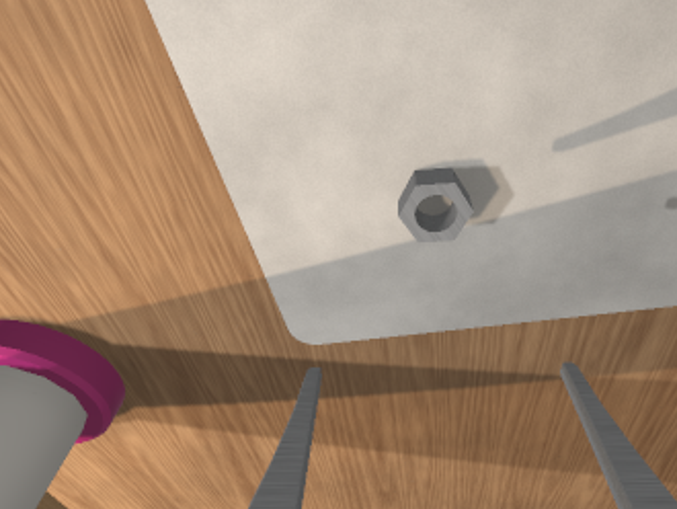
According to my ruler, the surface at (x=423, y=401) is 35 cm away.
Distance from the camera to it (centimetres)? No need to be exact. Based on your figure, 35 cm.
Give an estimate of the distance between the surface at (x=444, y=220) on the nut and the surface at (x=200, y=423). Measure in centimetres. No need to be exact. 29 cm
